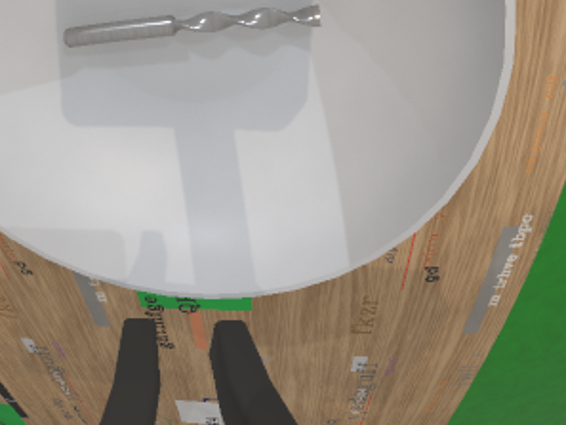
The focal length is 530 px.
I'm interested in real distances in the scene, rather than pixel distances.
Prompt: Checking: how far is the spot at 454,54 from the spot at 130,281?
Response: 143 millimeters.

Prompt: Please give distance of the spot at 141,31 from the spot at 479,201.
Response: 165 millimeters.

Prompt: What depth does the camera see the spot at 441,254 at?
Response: 263 millimeters.

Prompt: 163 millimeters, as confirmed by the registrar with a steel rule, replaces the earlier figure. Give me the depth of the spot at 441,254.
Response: 163 millimeters.

